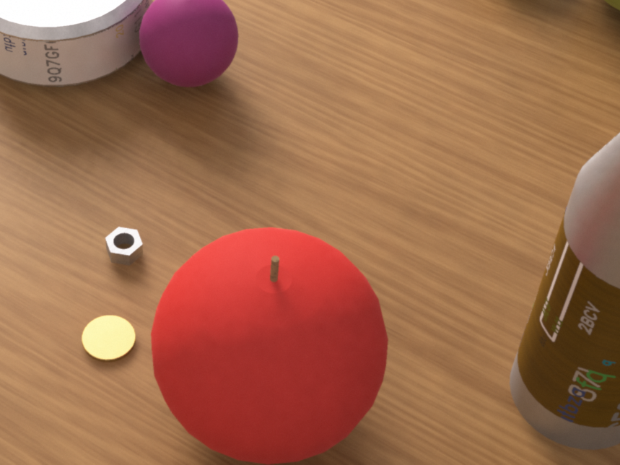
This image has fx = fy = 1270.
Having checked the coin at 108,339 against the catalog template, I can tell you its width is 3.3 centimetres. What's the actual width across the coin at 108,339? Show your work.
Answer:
Physical size = 3.3 cm (given)
There's nothing to calculate: the width is 3.3 cm.
